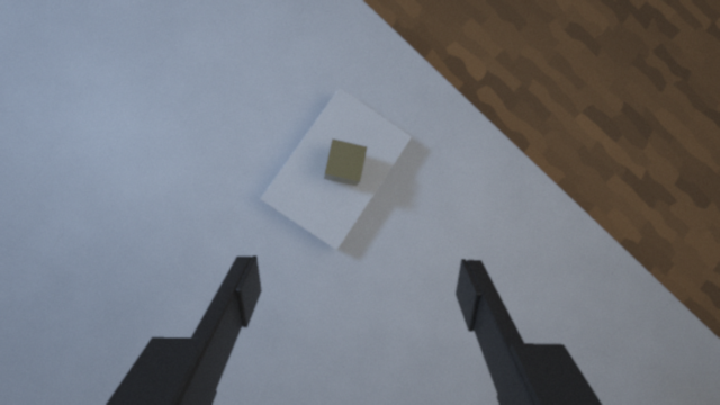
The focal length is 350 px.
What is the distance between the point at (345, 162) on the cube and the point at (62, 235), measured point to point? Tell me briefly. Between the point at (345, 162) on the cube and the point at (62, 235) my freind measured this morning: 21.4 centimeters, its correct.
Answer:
According to the information above, 21.4 centimeters.
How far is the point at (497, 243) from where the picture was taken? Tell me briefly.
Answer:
The depth is 29.3 centimeters.
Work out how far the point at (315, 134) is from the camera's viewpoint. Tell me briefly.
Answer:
It's 26.2 centimeters away.
